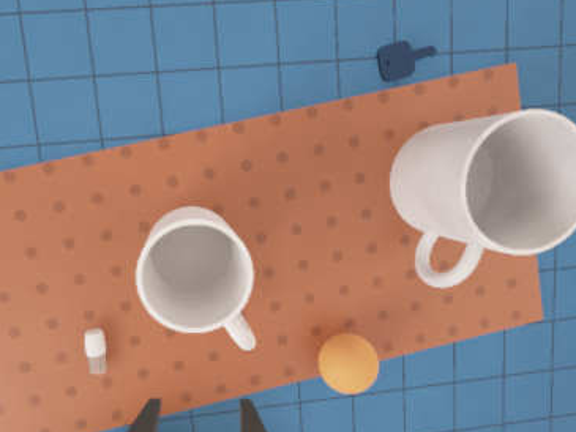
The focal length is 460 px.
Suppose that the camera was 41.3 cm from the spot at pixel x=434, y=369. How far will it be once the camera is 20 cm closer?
21.3 cm
